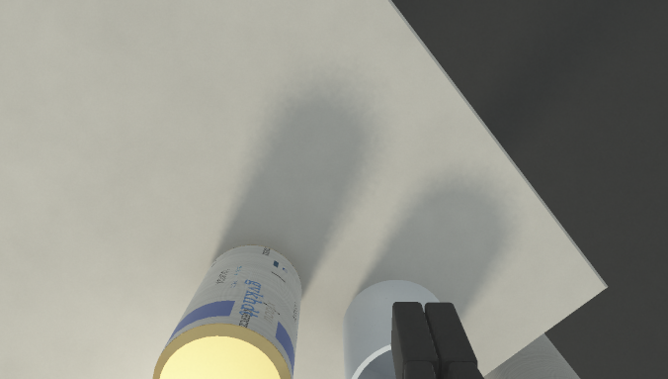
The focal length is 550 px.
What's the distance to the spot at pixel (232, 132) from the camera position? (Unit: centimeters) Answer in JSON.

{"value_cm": 35.5}

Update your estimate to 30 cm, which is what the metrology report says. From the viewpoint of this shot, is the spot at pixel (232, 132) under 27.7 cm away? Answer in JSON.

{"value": false}

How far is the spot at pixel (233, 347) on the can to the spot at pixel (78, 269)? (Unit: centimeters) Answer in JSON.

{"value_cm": 14.7}

